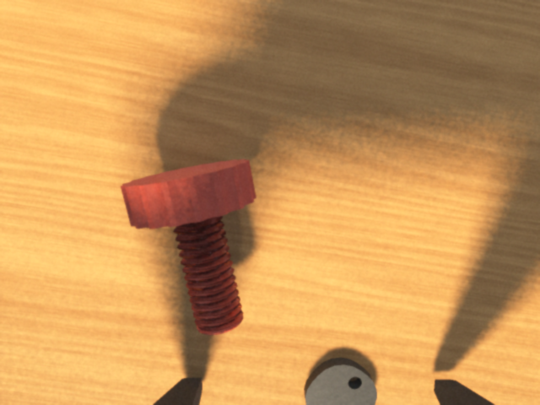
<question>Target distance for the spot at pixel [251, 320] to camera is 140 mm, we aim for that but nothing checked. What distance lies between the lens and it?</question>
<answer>Around 112 mm</answer>
